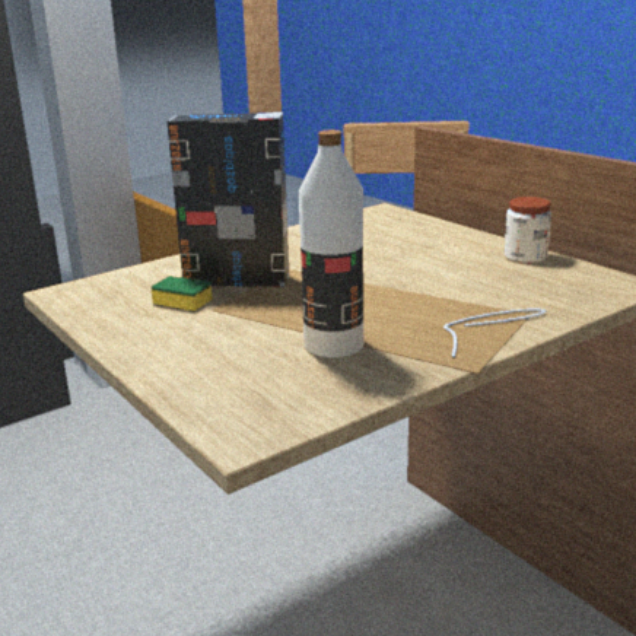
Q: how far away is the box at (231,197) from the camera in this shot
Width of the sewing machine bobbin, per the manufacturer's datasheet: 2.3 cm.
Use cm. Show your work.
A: Physical size ≈ 18.9 cm
Opposite edges: (176, 203), (285, 198)
Size in pixels = √((285 − 176)² + (203 − 198)²) = 109 px
Focal length ≈ 790 px
Distance from the camera = focal length × physical size / size in pixels = 790 × 18.9 / 109 = 137.0 cm
